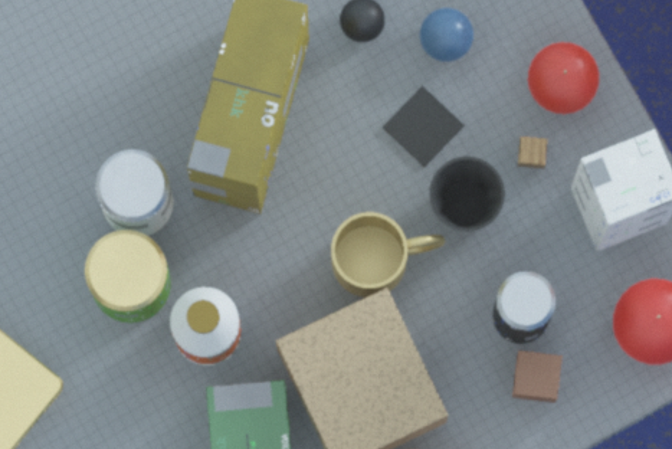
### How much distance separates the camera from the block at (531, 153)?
Approx. 4.32 m.

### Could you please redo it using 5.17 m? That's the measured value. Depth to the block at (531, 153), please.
5.17 m.

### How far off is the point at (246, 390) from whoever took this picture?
Approx. 5.09 m.

